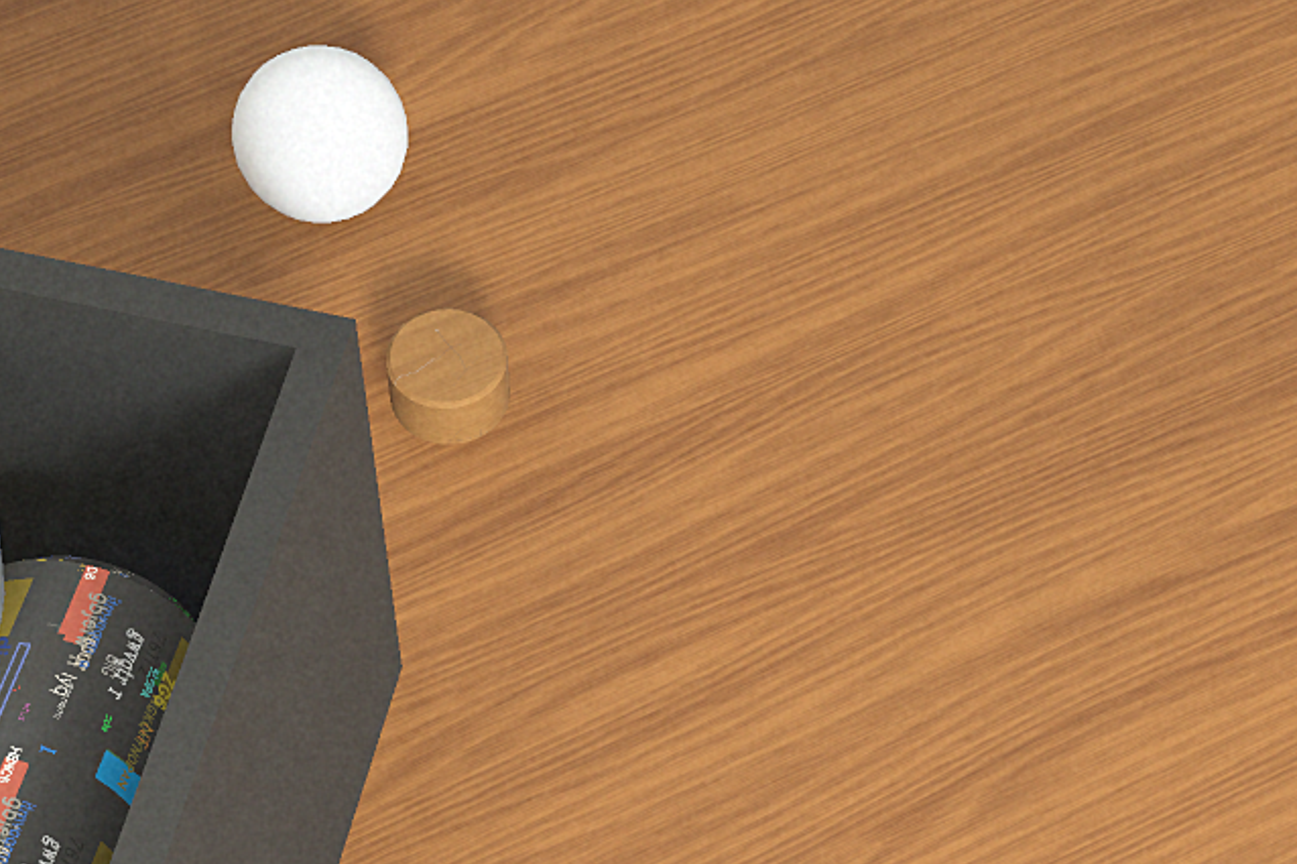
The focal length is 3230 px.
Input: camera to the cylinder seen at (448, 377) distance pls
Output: 94.4 centimetres
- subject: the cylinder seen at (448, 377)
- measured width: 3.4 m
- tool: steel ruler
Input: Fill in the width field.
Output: That 3.4 m doesn't fit this picture. I'd estimate 3.4 centimetres.
